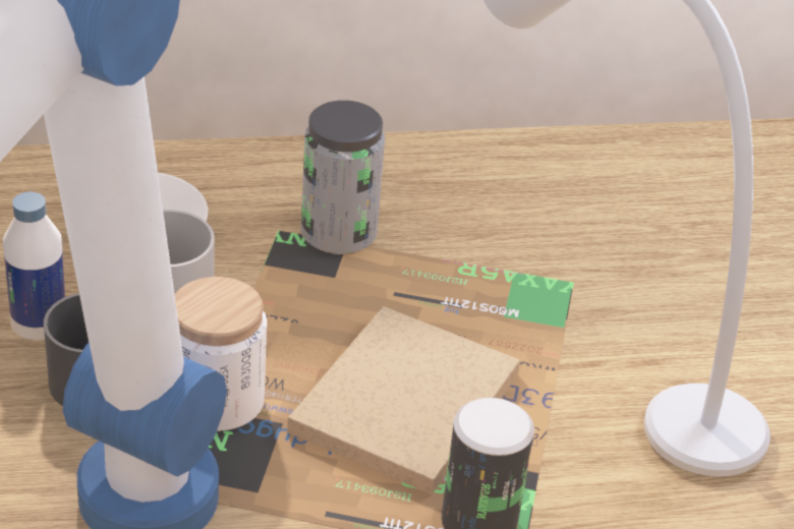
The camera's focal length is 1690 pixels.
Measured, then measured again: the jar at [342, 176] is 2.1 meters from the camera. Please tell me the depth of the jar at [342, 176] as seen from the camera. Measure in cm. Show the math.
Distance = 210.0 cm (as stated)
There's nothing to calculate: the depth is 210.0 cm.
